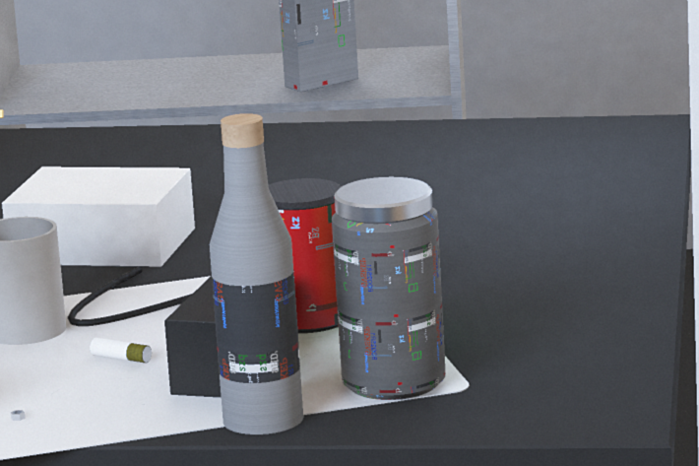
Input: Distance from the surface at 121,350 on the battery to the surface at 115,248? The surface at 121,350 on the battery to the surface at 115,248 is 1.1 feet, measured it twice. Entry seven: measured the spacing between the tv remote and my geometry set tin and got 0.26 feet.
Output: 1.1 feet
